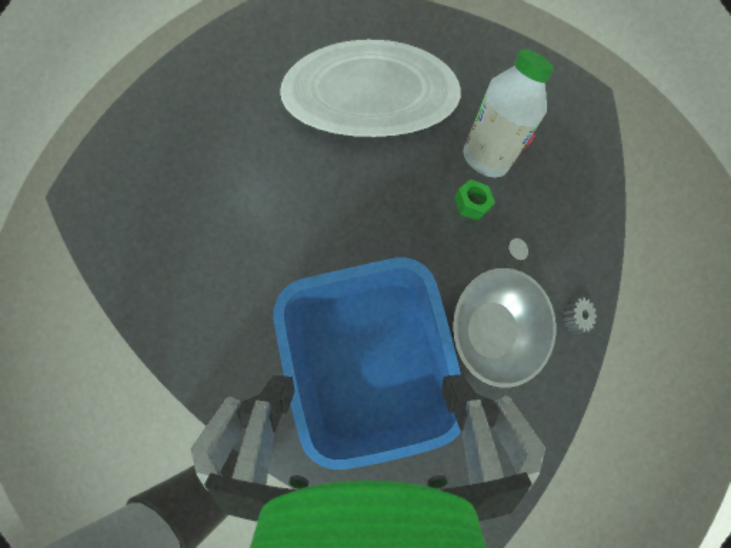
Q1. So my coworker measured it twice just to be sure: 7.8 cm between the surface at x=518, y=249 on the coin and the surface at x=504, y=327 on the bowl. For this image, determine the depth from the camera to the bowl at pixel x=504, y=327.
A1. approx. 21.6 cm

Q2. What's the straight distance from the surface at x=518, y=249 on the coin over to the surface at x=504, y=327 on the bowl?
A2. 7.8 cm

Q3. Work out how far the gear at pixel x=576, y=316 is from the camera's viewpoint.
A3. approx. 20.3 cm

